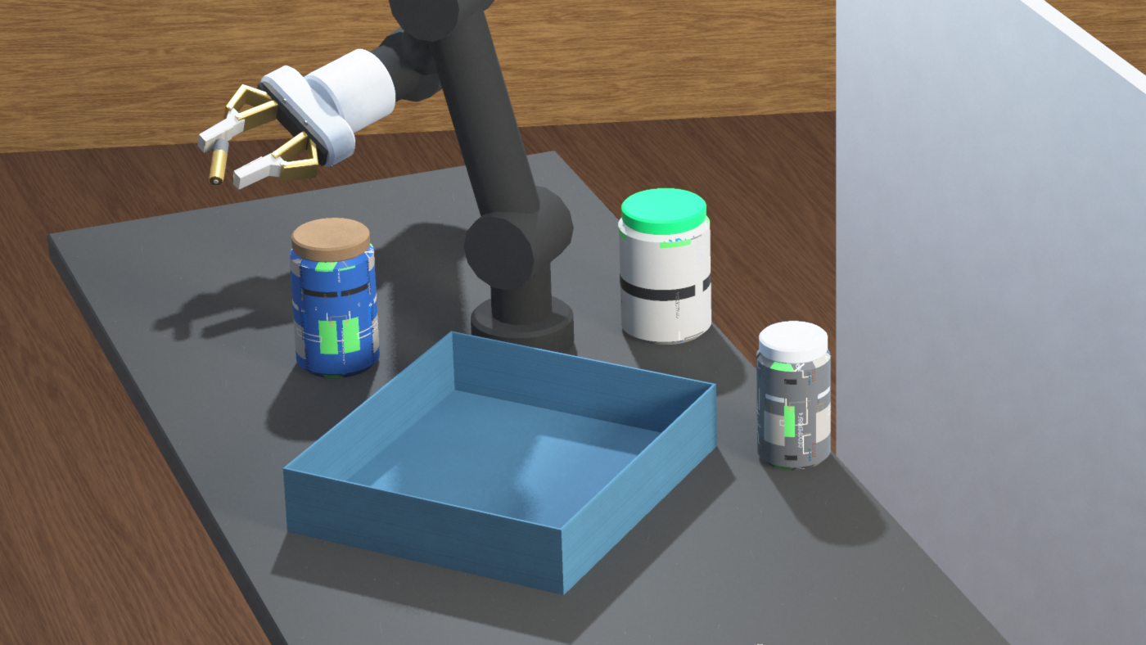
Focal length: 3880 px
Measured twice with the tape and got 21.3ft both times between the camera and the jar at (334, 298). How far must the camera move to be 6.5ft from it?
It works out to 14.8ft.
